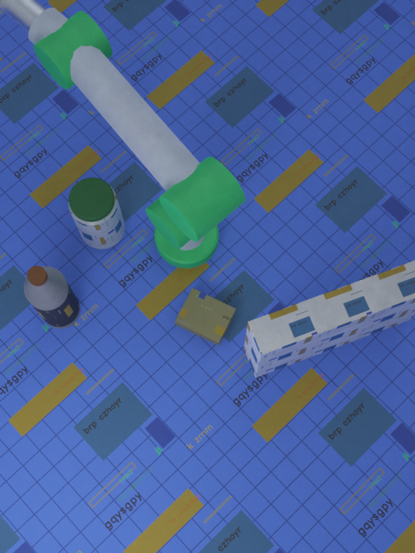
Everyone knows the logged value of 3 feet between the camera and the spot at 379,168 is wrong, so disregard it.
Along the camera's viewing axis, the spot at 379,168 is 5 feet out.
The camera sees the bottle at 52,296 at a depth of 4 feet.
